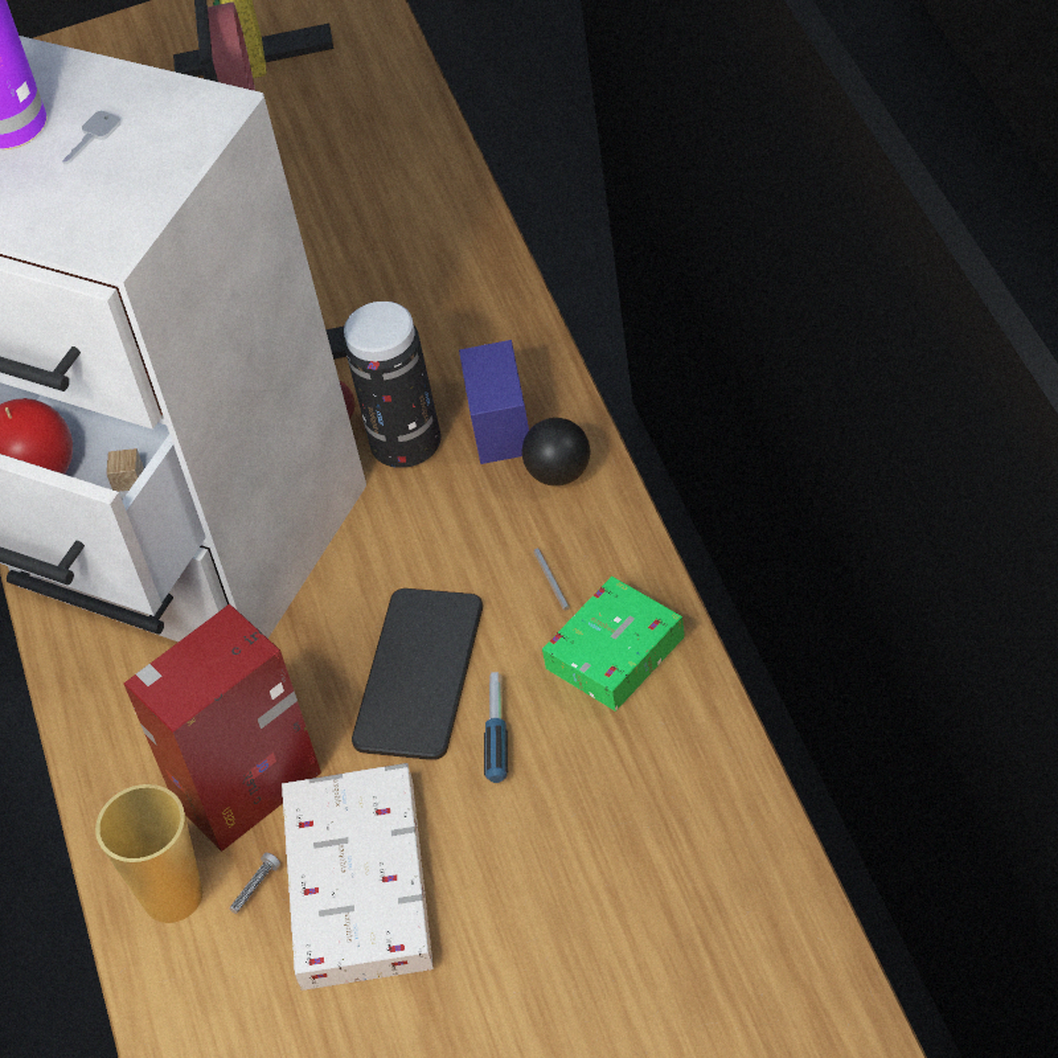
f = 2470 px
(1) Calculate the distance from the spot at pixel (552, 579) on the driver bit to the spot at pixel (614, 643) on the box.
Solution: 0.1 m.
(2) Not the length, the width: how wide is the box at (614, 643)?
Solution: 0.09 m.
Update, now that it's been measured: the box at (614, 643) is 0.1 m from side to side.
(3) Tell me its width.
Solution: 0.1 m.
